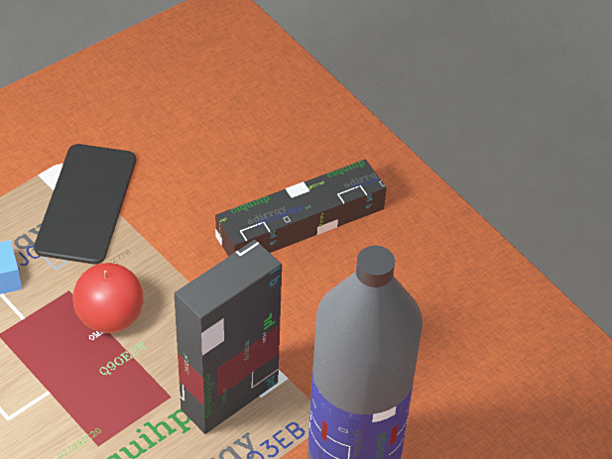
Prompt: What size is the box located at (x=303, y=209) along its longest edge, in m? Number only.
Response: 0.19

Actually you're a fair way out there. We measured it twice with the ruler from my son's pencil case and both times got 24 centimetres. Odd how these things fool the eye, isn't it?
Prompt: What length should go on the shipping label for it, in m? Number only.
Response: 0.24

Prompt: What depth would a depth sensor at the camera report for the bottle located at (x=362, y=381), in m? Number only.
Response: 1.62

